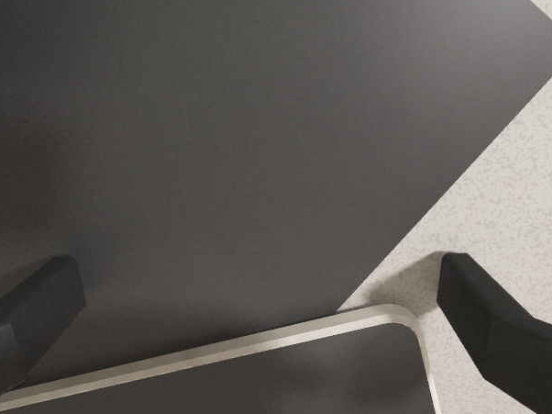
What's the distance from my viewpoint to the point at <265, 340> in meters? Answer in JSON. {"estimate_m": 0.12}
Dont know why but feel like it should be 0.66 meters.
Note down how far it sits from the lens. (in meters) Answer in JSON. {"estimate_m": 0.12}
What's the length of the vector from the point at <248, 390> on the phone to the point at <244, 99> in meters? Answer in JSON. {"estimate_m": 0.09}
